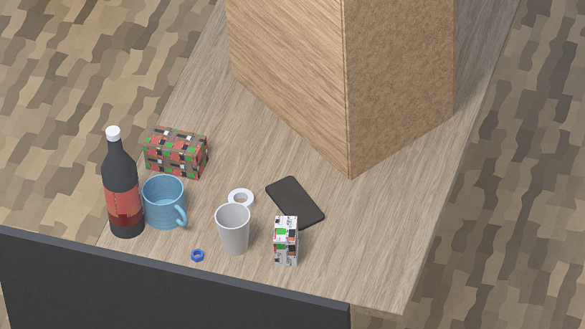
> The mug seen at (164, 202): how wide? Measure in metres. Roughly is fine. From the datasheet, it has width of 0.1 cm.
About 0.1 m, going by the photo. Is 0.1 cm a typo?
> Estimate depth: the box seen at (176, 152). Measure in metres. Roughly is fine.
5 m
